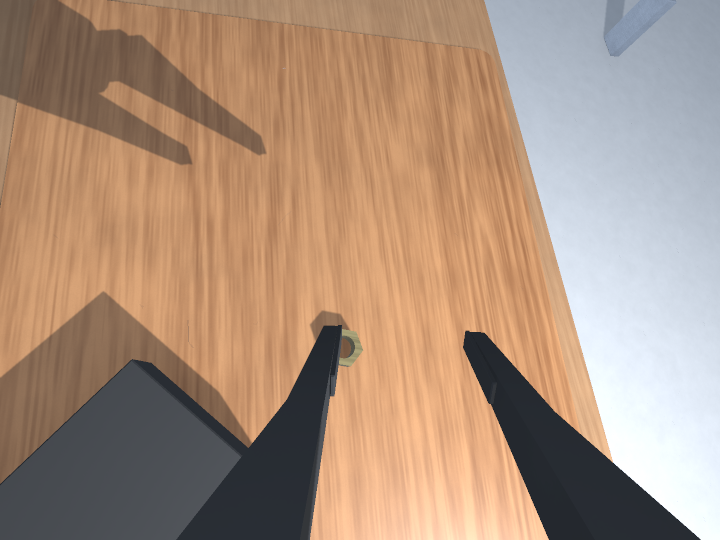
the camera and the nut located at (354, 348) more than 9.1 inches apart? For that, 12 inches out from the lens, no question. yes
